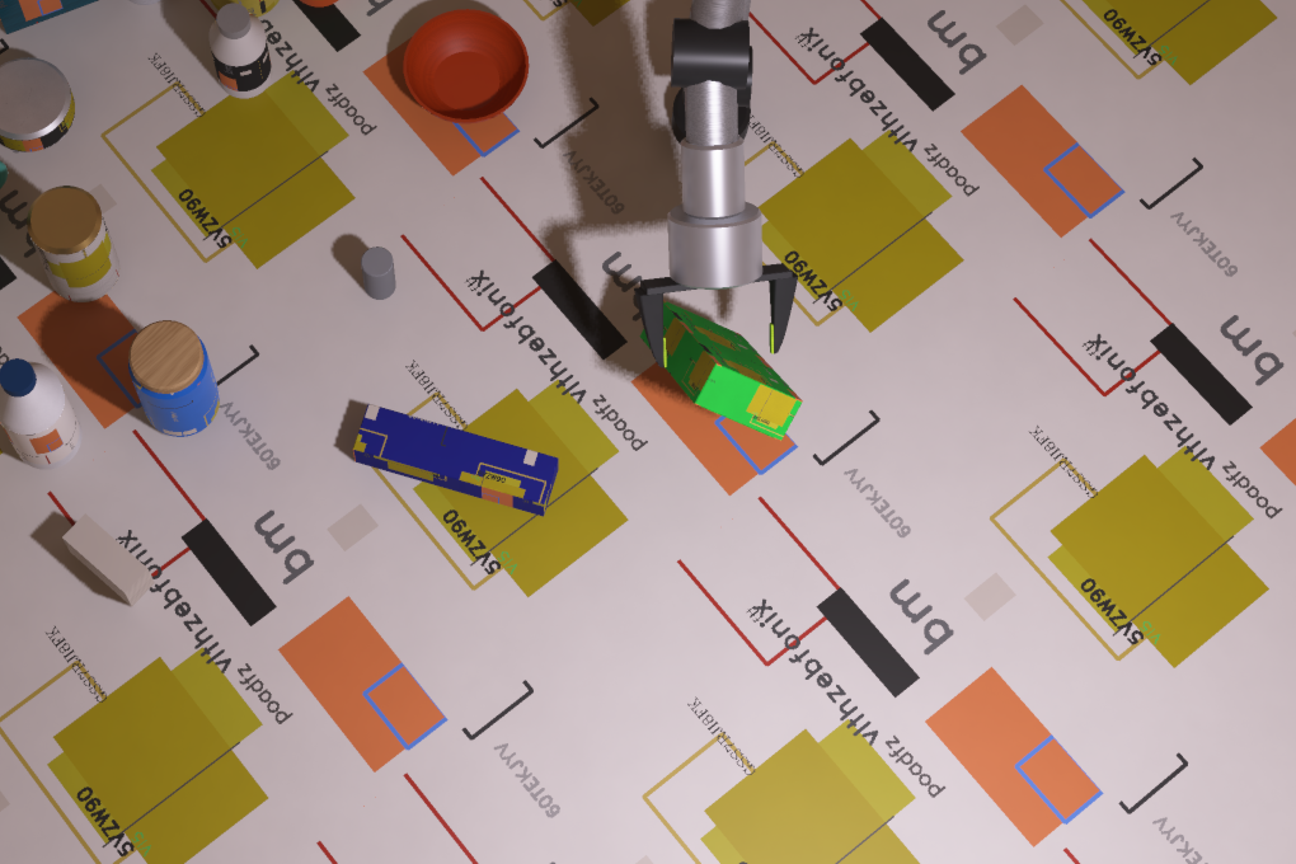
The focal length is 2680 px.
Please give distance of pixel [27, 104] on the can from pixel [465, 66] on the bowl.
0.41 m
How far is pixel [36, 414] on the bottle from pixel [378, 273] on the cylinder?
0.33 m
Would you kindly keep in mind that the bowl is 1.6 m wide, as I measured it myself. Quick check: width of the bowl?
About 0.11 m, going by the photo. Is 1.6 m a typo?
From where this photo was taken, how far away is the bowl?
2.53 m
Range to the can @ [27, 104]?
2.49 m
